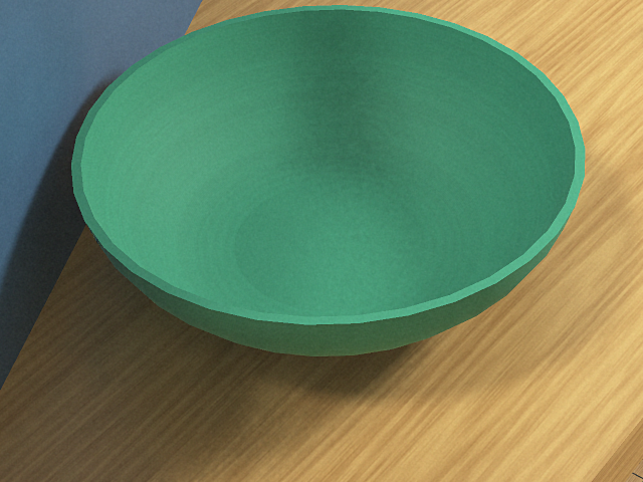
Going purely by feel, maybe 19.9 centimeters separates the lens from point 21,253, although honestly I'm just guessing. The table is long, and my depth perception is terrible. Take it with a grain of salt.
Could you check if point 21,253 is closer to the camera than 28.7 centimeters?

no

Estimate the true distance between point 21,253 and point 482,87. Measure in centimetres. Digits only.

16.5

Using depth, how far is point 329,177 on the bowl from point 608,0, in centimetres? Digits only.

16.4

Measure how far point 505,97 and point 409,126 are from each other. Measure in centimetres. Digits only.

3.8

